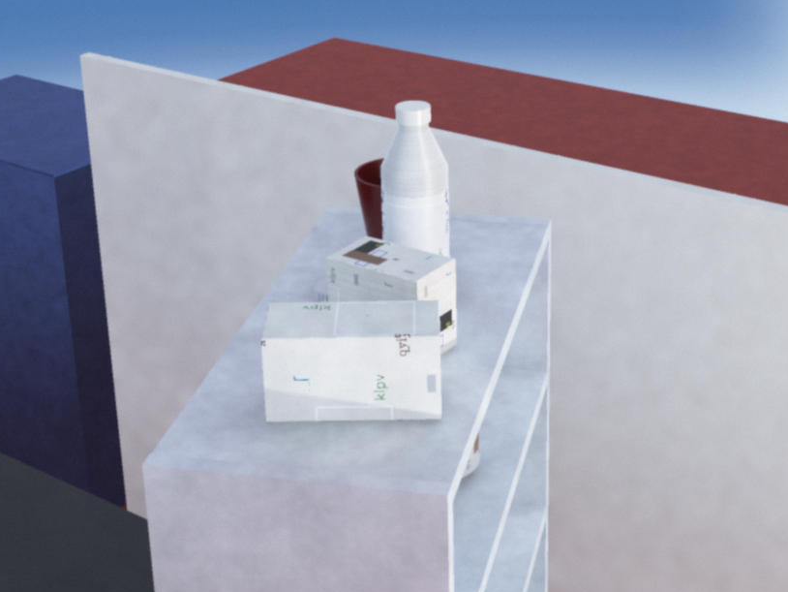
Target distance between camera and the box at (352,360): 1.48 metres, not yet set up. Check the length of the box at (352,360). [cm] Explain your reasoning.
Depth ≈ 124.4 cm
Edges: (263, 362), (440, 359)
Apparent span = √((440 - 263)² + (362 - 359)²) = 177 px
Focal length ≈ 1630 px
Actual span = depth · apparent span / focal length = 124.4 · 177 / 1630 = 13.5 cm
